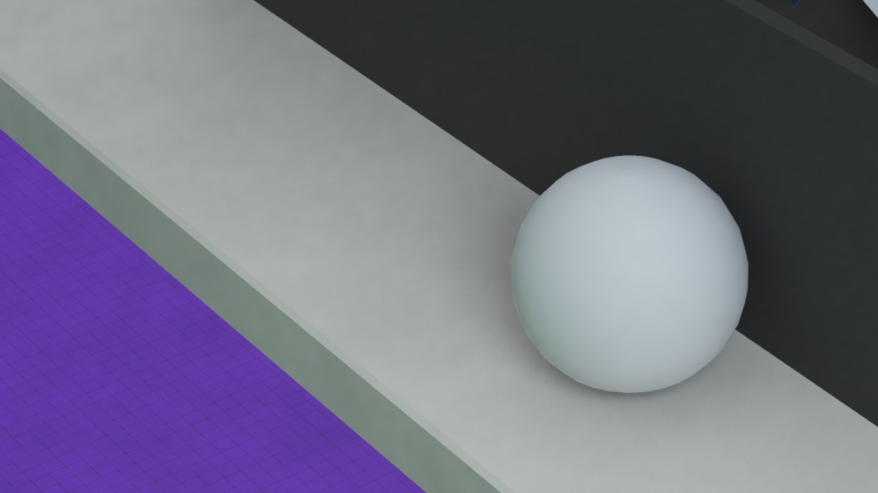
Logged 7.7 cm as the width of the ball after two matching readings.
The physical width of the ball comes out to 7.7 cm.
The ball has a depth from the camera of 91.9 cm.
